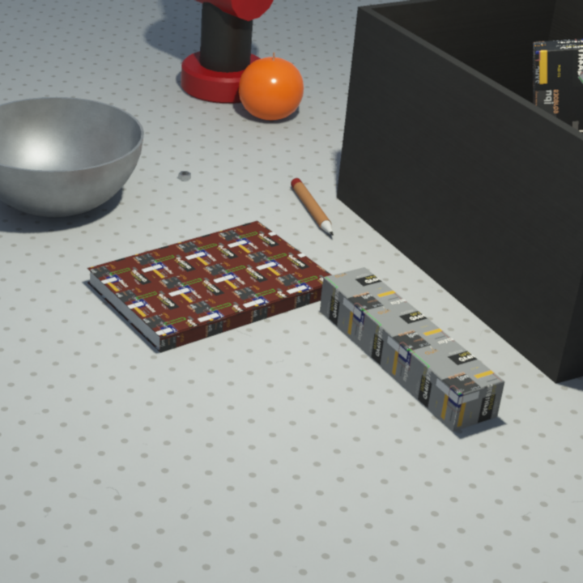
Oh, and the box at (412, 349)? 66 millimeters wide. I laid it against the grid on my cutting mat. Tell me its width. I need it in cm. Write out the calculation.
Real size = 6.6 cm (as stated)
There's nothing to calculate: the width is 6.6 cm.
